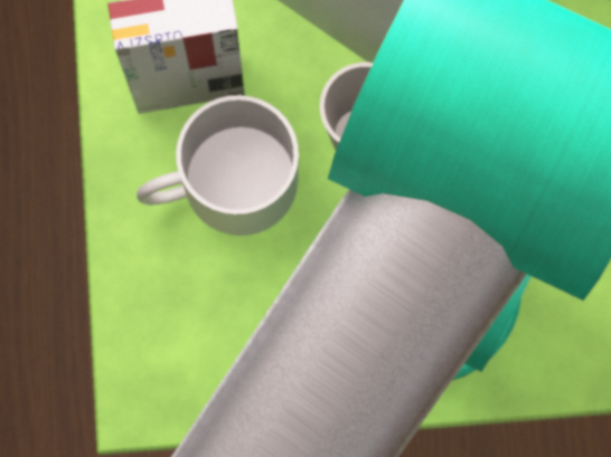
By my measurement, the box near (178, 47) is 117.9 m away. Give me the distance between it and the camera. 117.9 m can't be right. It looks like about 117.9 centimeters.
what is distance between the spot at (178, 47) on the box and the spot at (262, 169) About 17 centimeters.
